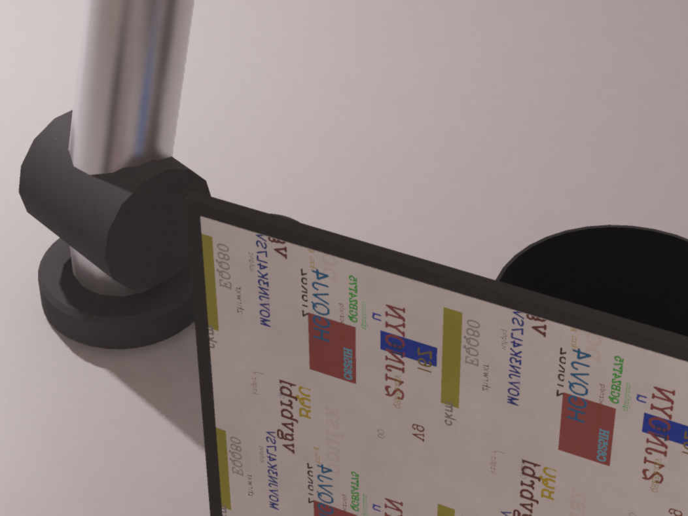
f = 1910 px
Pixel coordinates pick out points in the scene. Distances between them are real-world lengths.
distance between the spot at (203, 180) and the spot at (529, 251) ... 265 mm
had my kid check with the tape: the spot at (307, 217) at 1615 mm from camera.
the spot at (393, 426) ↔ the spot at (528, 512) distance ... 81 mm
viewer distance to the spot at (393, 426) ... 983 mm
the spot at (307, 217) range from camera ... 1615 mm
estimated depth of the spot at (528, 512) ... 975 mm
